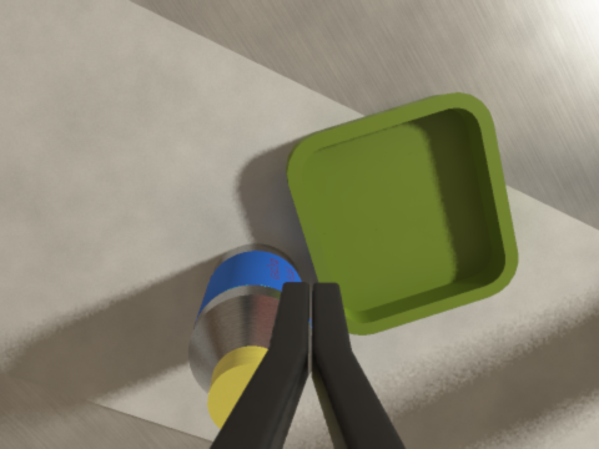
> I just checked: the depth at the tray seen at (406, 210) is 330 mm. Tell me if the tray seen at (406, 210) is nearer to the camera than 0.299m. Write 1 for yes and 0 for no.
0
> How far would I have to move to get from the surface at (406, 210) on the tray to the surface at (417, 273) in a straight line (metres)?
Straight line: 0.05m.
